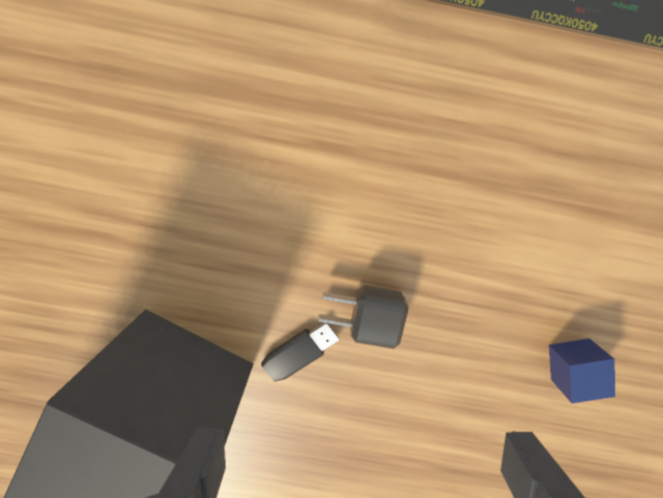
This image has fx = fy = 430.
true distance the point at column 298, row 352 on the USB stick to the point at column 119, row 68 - 0.168 m
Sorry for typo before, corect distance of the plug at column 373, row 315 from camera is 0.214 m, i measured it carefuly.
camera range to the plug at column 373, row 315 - 0.214 m
